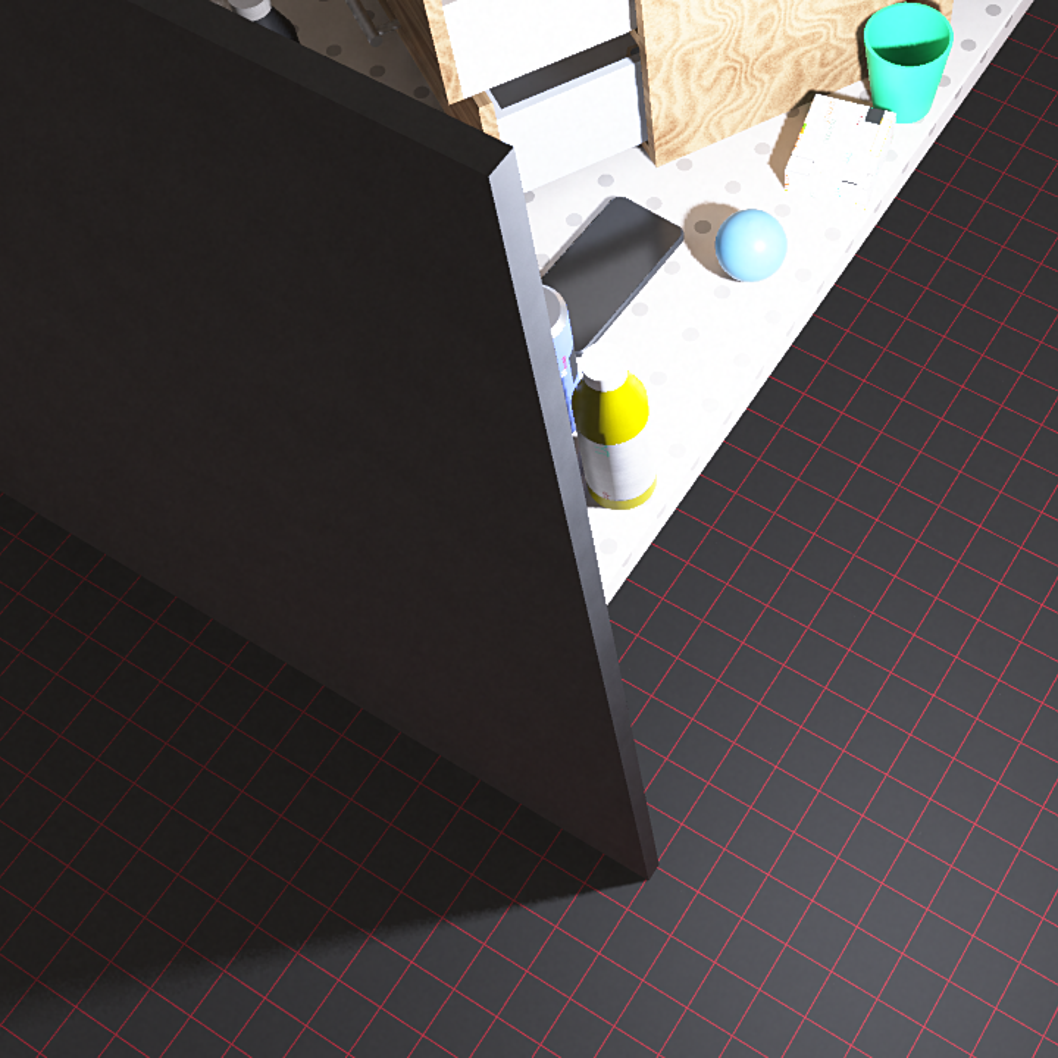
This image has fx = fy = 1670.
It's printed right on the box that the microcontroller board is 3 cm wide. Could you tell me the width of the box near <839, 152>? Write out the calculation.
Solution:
Depth ≈ 134.0 cm
Opposite edges: (797, 141), (884, 162)
Apparent span = √((884 - 797)² + (162 - 141)²) = 89 px
True span = depth × apparent span / focal length = 134.0 × 89 / 1670 = 7.1 cm
